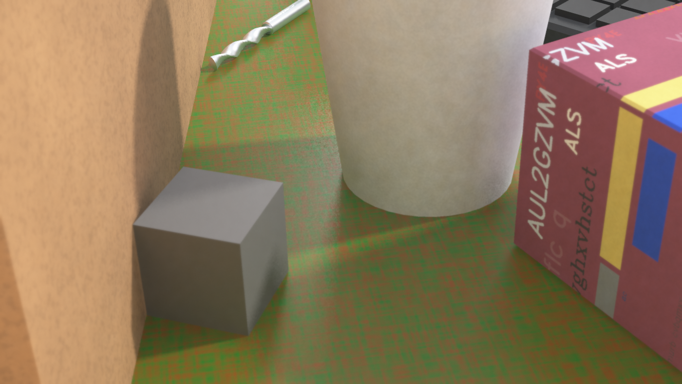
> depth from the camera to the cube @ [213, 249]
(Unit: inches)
~10.8 in
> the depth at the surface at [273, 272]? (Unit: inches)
~11.7 in
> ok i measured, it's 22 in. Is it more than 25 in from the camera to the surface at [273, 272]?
no
